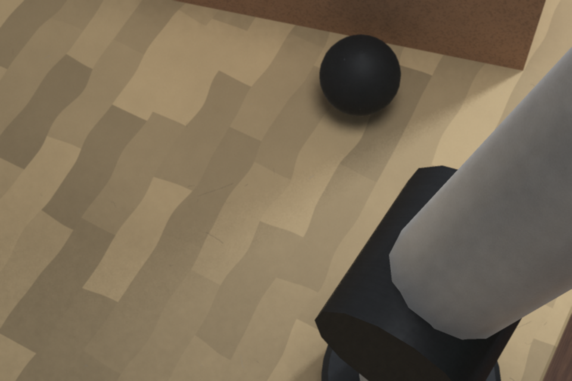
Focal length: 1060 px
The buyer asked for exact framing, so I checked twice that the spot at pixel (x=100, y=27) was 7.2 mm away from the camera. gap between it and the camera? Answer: That 7.2 mm doesn't fit this picture. I'd estimate 808 mm.
